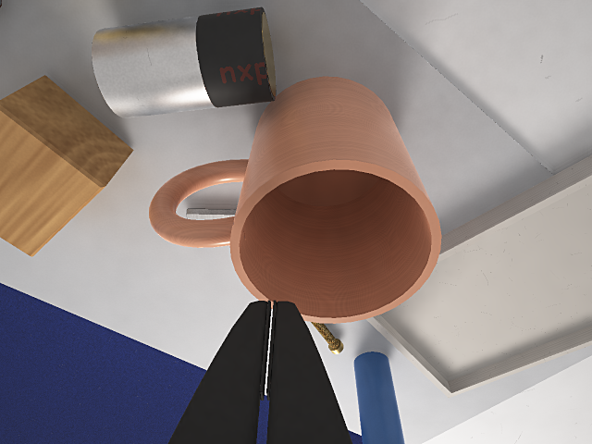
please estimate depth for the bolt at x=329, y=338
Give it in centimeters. Its depth is about 26.4 cm.
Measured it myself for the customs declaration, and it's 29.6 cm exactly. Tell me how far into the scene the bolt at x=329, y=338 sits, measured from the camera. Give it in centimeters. Based on your figure, 29.6 cm.
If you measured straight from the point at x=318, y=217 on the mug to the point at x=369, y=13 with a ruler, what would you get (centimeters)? 10.2 cm
